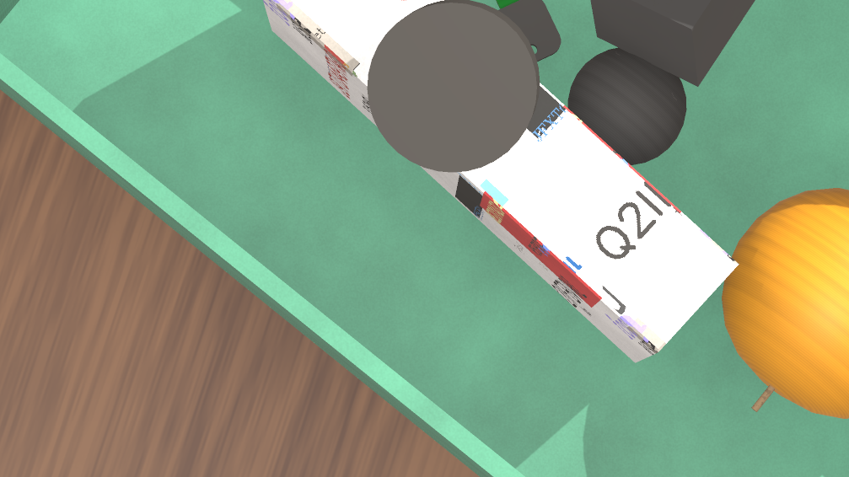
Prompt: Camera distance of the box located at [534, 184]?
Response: 932 mm.

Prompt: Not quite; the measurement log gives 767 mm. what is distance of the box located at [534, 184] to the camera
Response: 767 mm.

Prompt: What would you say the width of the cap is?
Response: 47 mm.

